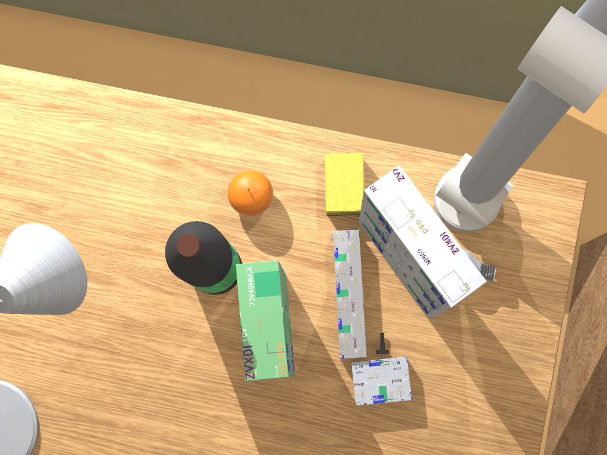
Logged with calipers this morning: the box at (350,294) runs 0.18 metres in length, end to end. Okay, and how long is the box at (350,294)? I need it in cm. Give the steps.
True span = 18.0 cm (from the question)
Answer: 18.0 cm
